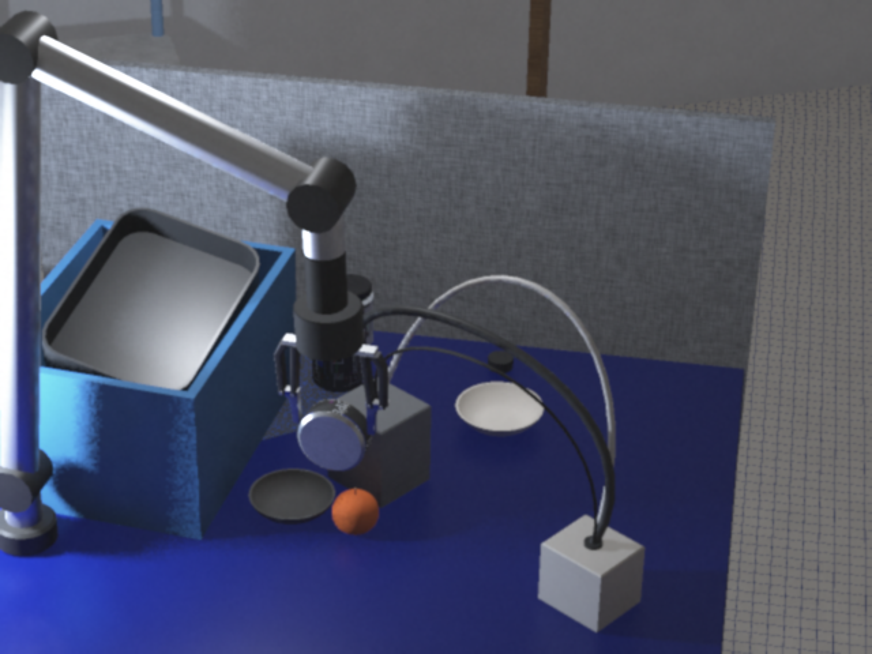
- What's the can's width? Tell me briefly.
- About 0.08 meters across.
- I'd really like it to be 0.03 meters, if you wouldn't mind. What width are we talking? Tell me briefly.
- Looks like 0.08 meters.
